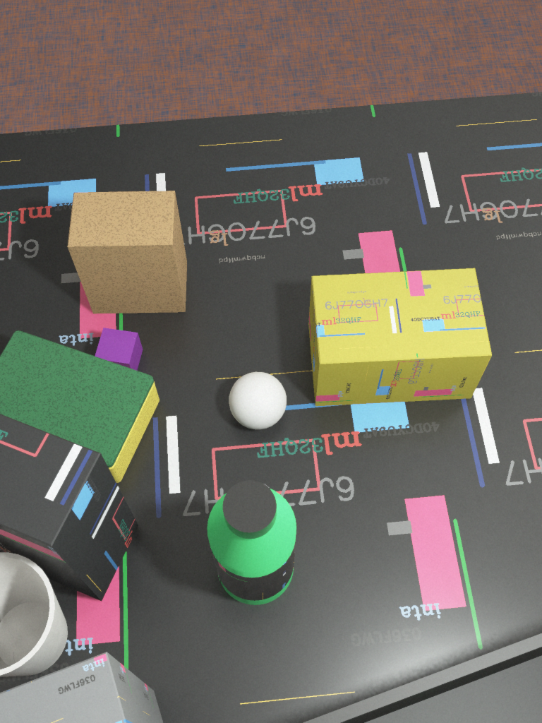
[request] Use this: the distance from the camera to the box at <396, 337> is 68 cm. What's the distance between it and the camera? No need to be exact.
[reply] According to the information above, 68 cm.
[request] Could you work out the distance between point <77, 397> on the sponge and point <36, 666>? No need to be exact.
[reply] 21 cm
